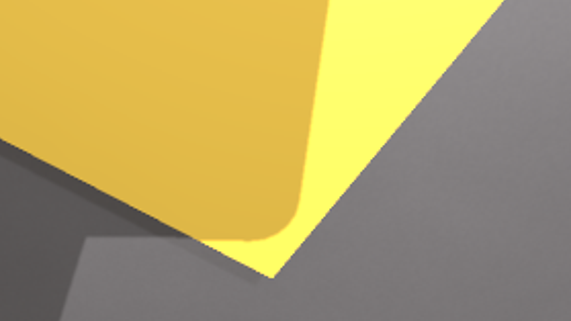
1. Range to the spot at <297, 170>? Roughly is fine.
0.12 m
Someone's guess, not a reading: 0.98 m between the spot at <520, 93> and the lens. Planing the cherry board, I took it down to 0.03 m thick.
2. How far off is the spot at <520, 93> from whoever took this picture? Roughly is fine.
0.12 m
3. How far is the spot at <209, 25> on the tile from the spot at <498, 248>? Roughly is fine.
0.06 m
